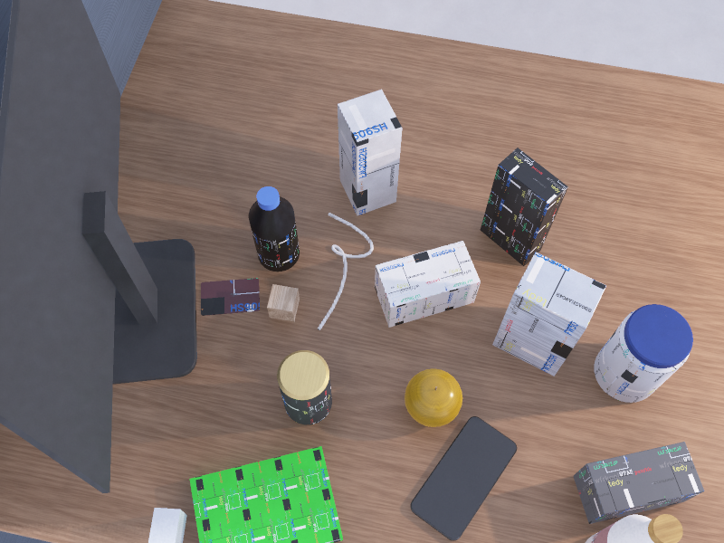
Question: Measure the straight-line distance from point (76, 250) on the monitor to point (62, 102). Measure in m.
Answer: About 0.165 m.

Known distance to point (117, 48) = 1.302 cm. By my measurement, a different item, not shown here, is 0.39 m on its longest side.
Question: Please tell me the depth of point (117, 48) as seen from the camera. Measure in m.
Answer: It looks closer to 1.302 m, so I'd double-check that 1.302 cm.

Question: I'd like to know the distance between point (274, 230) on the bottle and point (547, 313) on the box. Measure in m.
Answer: Straight line: 0.381 m.

